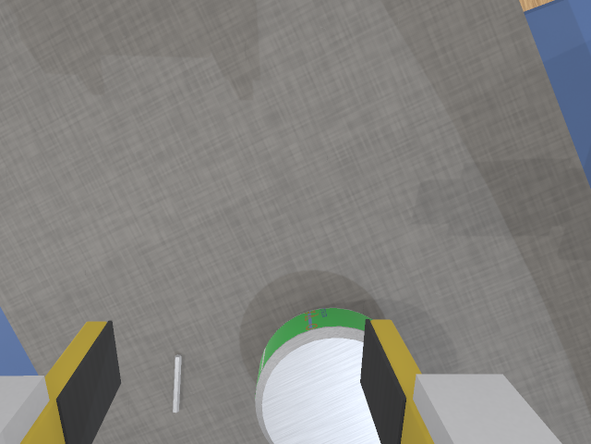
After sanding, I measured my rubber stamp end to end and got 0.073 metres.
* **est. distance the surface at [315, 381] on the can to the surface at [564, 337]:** 0.144 metres.
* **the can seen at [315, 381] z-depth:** 0.202 metres.
